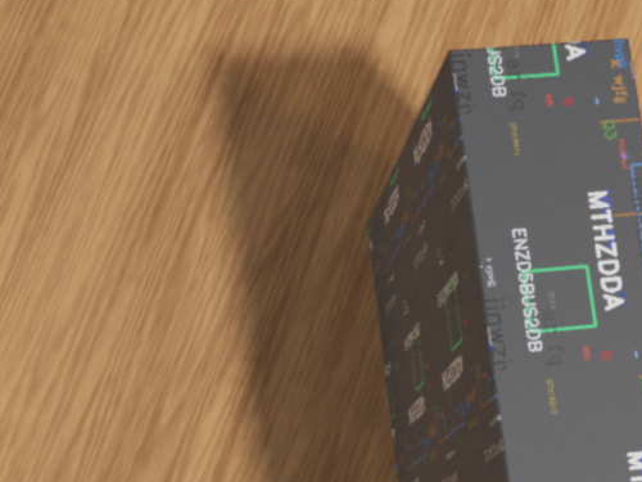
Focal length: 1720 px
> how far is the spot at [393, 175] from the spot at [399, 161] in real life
1.8 cm
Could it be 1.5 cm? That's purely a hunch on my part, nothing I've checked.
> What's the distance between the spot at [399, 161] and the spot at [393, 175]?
1.8 cm
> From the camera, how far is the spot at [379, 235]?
72.3 cm
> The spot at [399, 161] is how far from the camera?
65.7 cm
